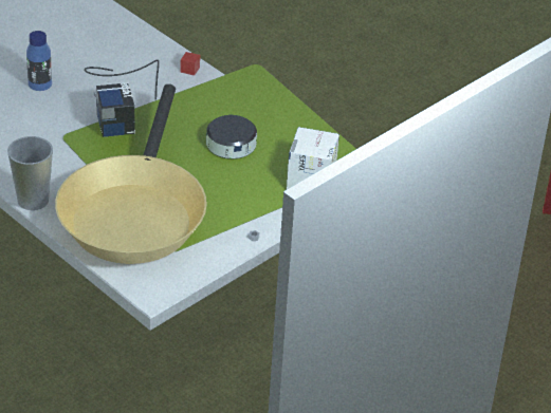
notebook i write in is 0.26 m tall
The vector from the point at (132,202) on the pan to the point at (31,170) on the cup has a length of 0.18 m.
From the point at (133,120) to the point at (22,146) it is 0.24 m.
